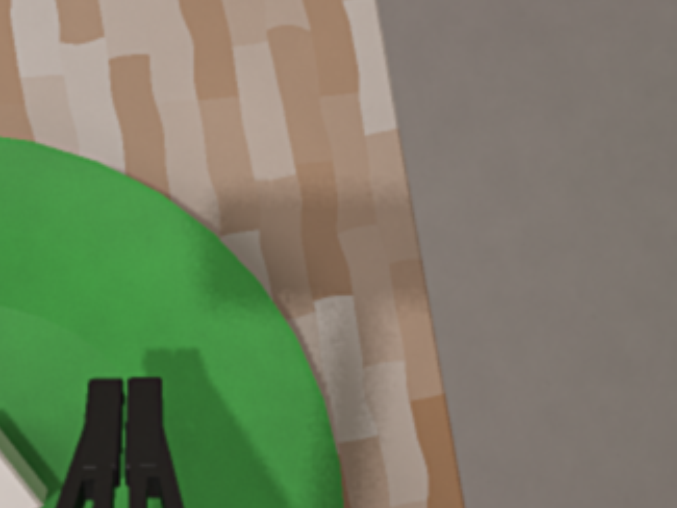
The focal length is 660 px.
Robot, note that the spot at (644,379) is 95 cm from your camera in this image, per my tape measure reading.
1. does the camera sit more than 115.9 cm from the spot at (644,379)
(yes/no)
no
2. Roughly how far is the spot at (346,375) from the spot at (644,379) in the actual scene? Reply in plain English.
The direct distance between the spot at (346,375) and the spot at (644,379) works out to 83.2 cm.
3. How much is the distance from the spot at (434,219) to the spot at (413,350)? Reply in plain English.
The distance from the spot at (434,219) to the spot at (413,350) is 65.5 cm.
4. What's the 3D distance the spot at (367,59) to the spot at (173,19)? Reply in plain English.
A straight line from the spot at (367,59) to the spot at (173,19) would be 6.4 cm long.
